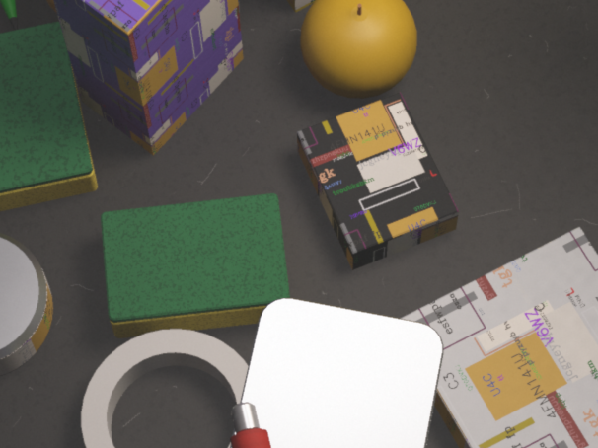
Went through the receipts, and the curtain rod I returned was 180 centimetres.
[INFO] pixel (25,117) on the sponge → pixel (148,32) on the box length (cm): 14
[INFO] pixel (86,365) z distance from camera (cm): 112
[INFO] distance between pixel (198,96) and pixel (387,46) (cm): 13
